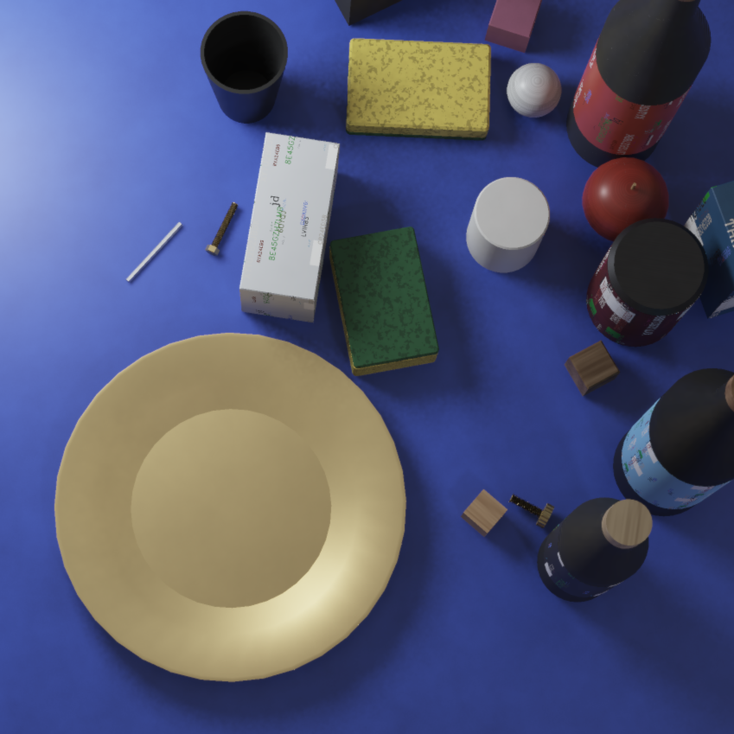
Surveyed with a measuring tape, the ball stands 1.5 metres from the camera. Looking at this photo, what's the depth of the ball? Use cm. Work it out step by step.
Distance ≈ 150.0 cm, as given
Answer: 150.0 cm
